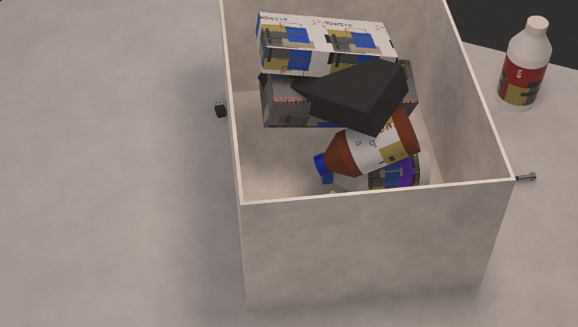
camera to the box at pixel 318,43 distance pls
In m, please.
Around 1.035 metres.
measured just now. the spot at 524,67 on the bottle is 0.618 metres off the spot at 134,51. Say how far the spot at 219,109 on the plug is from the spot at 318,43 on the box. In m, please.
Around 0.267 metres.
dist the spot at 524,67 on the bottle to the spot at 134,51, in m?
0.618 metres.
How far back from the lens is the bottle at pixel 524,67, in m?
Around 1.182 metres.
